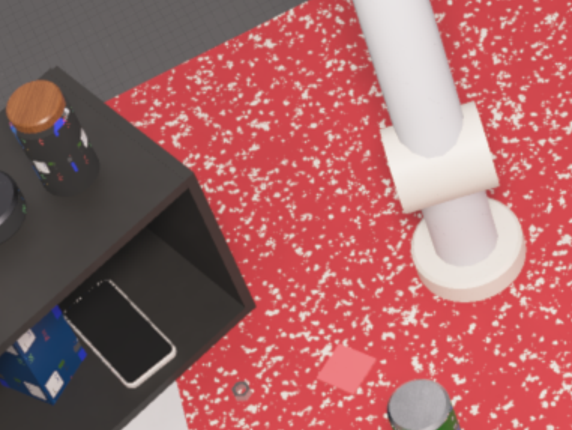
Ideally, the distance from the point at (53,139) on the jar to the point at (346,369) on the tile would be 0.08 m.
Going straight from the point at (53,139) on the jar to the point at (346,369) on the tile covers 0.43 m.
